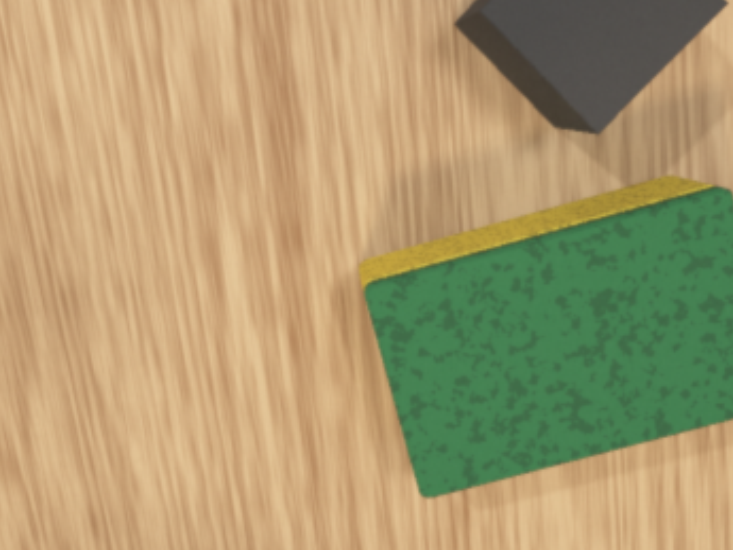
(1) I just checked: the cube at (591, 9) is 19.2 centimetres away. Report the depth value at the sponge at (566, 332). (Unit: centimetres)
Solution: The range from the camera to the sponge at (566, 332) is 21 centimetres.
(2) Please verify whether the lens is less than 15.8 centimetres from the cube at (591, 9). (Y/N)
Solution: N
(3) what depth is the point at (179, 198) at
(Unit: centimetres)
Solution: The camera sees the point at (179, 198) at a depth of 23.2 centimetres.
